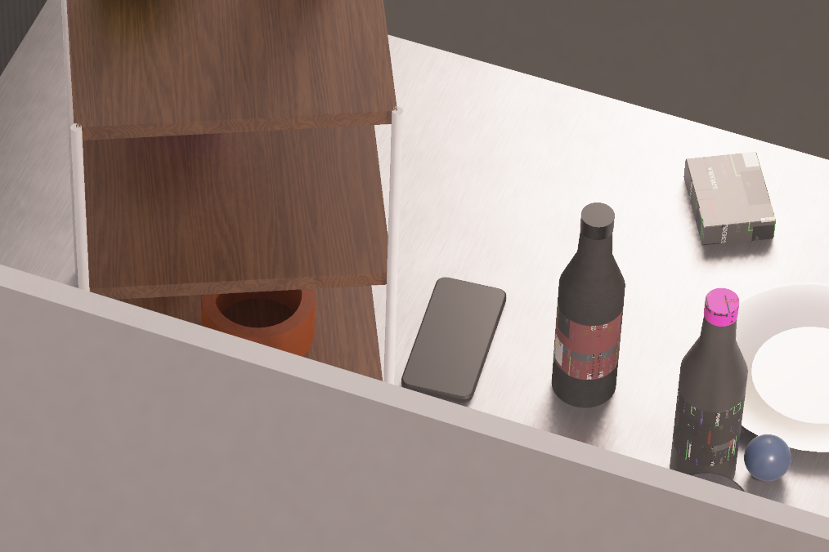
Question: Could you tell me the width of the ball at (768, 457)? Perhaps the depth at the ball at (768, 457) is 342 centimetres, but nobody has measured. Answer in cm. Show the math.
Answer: Distance: about 395.4 cm
Edges: (744, 457), (790, 457)
Size in pixels = 790 - 744 = 46 px
Focal length: about 4380 px
Physical size = distance * size in pixels / focal length = 395.4 * 46 / 4380 = 4.2 cm
